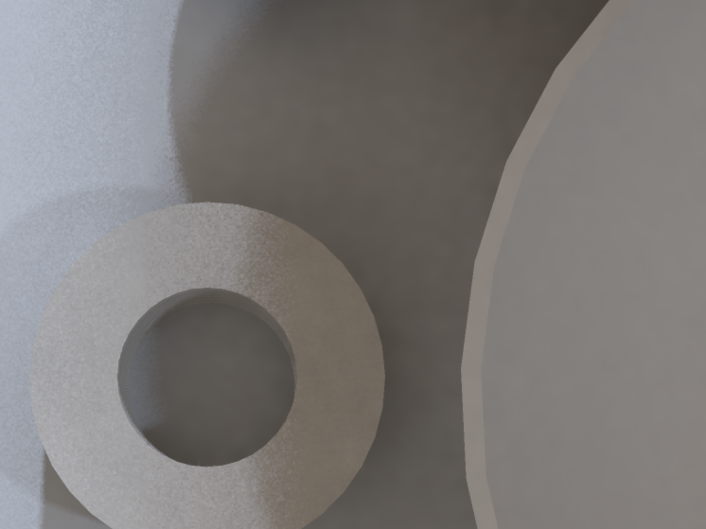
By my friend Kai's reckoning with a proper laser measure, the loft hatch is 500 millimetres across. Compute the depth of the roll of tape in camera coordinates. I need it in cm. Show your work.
Actual size: about 6.3 cm
Opposite edges: (82, 504), (332, 254)
Size in the image = sqrt((332 - 82)^2 + (504 - 254)^2) = 354 px
Focal length: about 1320 px
Depth = focal length * actual size / size in the image = 1320 * 6.3 / 354 = 23.5 cm
